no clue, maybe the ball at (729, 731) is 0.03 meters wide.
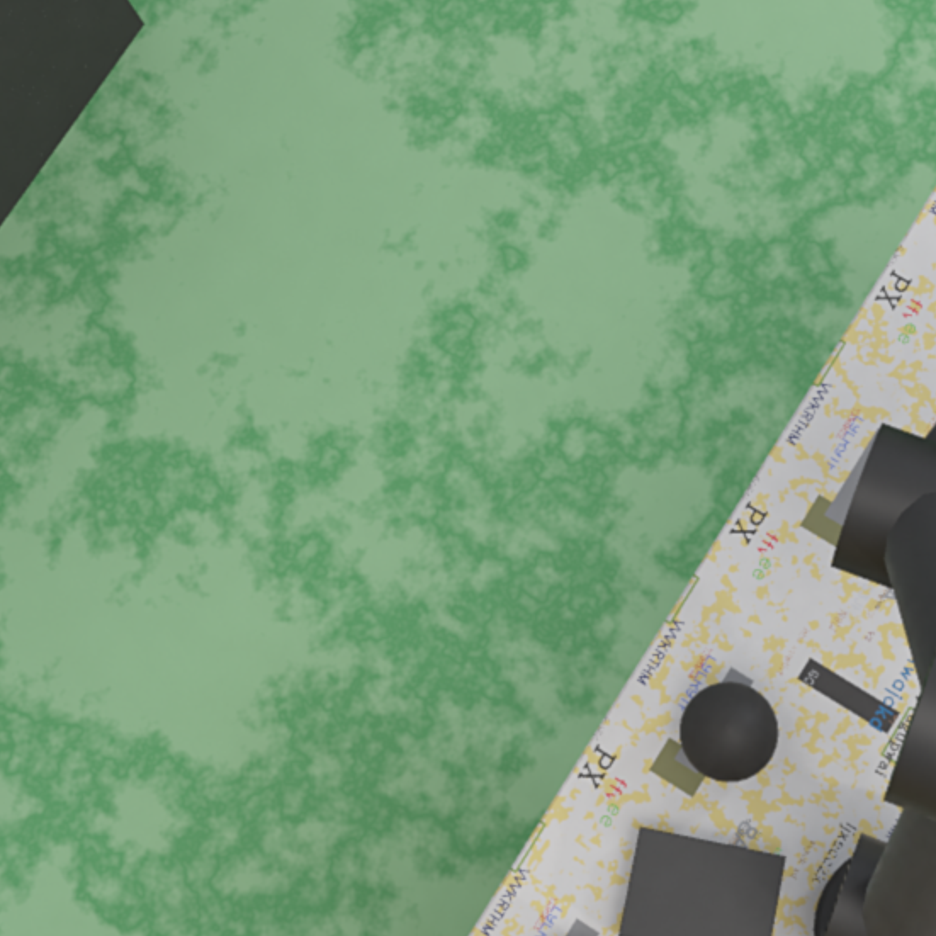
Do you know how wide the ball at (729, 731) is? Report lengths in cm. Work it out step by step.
Depth ≈ 148.0 cm
Edge pixels: (680, 732), (777, 732)
Size in the image = 777 - 680 = 97 px
Focal length ≈ 2250 px
True size = depth · size in the image / focal length = 148.0 · 97 / 2250 = 6.4 cm
